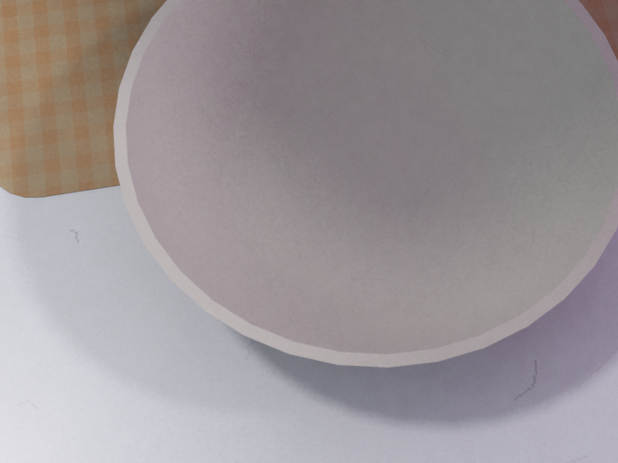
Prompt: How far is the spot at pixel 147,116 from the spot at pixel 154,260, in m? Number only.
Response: 0.038

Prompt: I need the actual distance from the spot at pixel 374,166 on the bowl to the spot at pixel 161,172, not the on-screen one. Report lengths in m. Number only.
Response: 0.057

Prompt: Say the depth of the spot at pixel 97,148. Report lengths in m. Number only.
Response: 0.3

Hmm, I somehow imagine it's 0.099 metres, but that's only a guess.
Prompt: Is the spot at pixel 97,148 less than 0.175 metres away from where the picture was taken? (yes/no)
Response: No

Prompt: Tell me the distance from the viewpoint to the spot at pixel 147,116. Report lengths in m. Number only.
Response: 0.275

